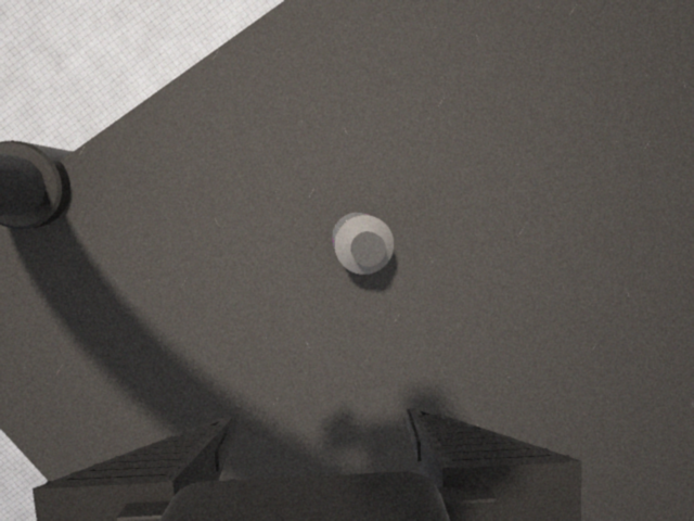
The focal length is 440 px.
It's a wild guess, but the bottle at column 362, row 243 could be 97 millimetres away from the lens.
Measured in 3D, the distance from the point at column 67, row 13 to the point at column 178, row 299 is 996 millimetres.
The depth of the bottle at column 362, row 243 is 385 millimetres.
